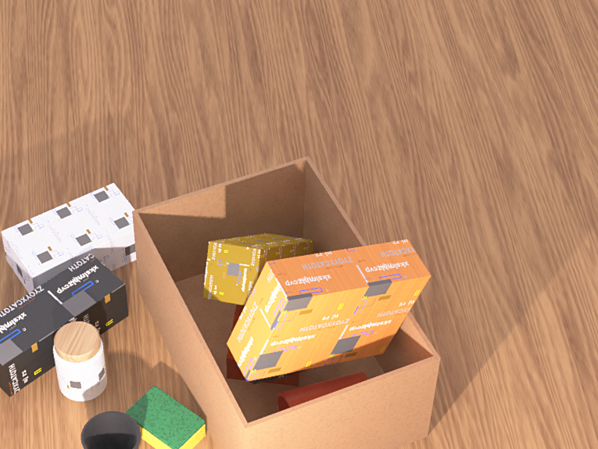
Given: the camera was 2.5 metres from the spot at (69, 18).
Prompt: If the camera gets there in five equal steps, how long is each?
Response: That comes to 0.5 metres.

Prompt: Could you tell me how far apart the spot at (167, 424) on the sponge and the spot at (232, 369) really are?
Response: The 3D distance between the spot at (167, 424) on the sponge and the spot at (232, 369) comes to 0.13 metres.

